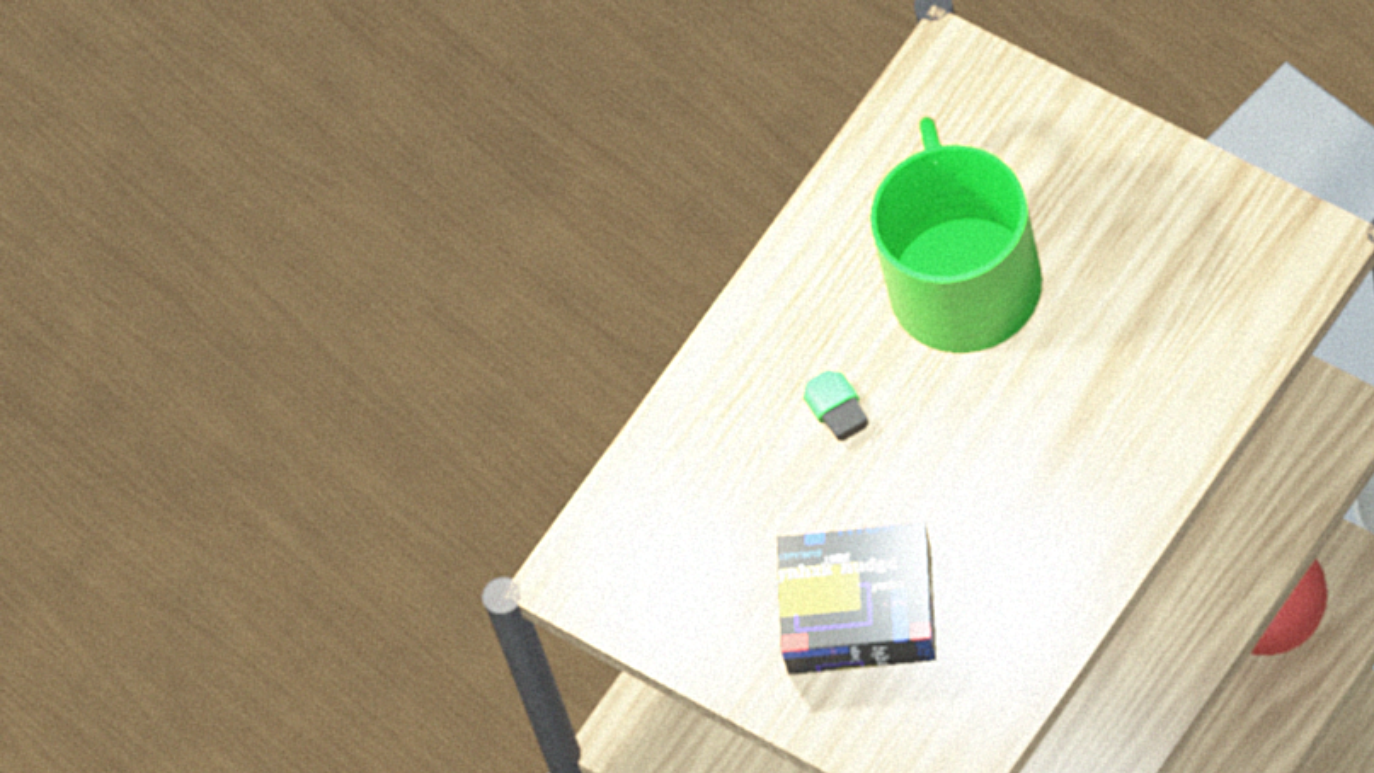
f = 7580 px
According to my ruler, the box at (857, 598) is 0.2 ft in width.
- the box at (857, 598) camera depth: 9.8 ft
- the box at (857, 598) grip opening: 0.2 ft
